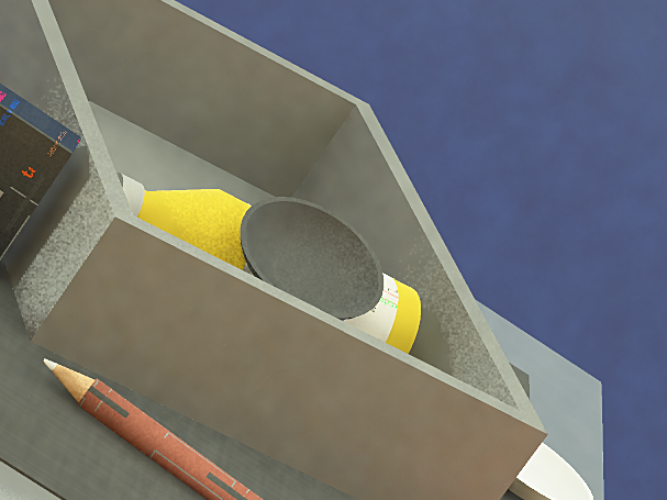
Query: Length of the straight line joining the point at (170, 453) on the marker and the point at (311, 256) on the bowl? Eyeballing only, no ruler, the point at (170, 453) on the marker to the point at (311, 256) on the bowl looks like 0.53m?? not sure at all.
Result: 0.22m.
